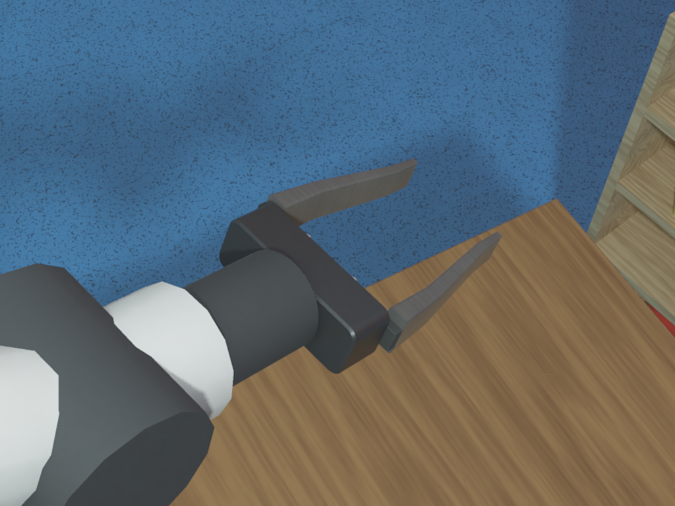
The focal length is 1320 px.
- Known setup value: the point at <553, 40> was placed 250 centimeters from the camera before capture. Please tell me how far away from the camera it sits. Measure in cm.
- 250 centimeters
